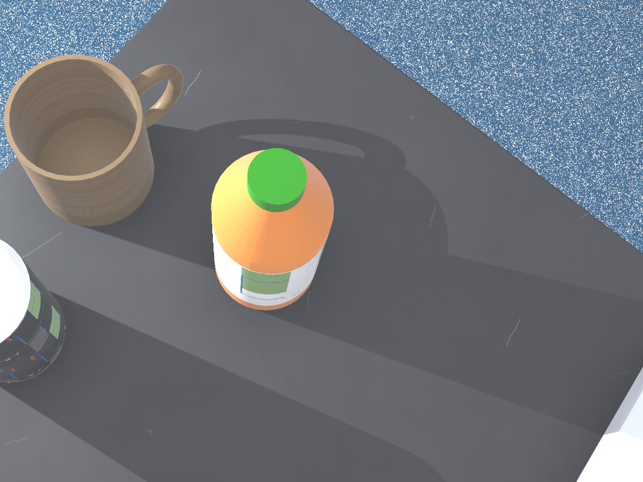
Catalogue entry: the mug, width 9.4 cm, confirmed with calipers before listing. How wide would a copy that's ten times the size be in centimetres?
94 centimetres

